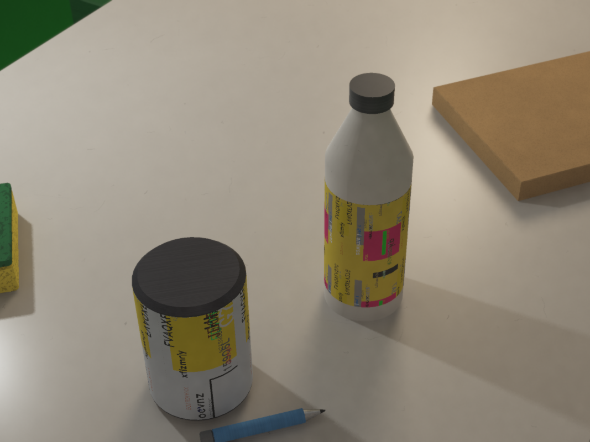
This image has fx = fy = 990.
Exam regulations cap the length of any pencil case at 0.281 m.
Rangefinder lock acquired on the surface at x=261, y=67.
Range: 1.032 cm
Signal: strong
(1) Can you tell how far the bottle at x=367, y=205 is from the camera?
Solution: Approximately 0.677 m.
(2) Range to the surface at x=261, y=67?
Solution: I think there's been a mix-up: it looks like 1.032 m, not 1.032 cm.
